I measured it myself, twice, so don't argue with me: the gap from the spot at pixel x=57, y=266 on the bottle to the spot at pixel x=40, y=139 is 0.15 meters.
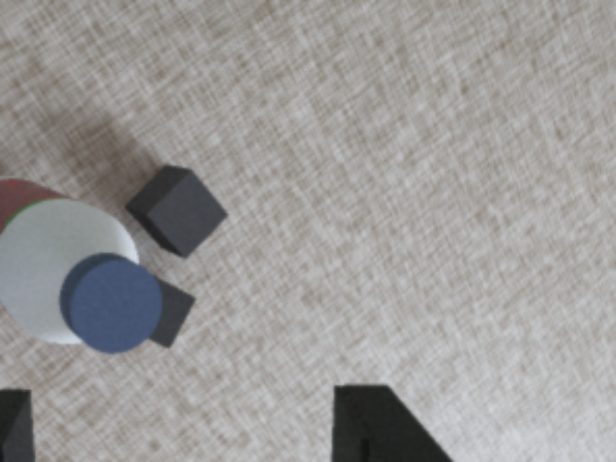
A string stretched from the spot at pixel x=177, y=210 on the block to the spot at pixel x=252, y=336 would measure 0.112 meters.
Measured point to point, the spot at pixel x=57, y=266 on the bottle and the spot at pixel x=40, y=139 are 0.15 meters apart.
